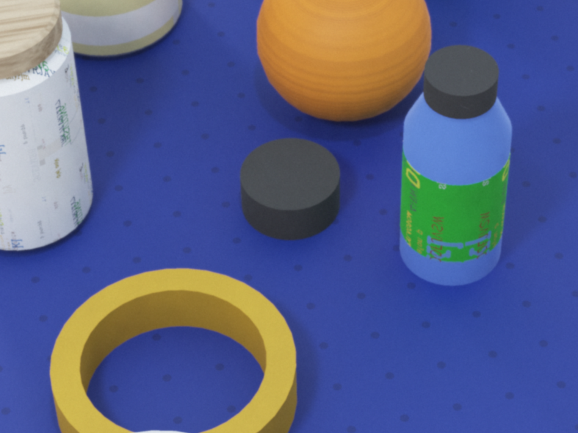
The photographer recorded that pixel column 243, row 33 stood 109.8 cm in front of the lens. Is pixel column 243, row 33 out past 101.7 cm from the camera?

yep

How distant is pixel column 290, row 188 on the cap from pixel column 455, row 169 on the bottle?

11.2 cm

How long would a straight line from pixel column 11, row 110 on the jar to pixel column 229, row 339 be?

15.7 cm

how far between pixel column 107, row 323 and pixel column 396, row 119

22 cm

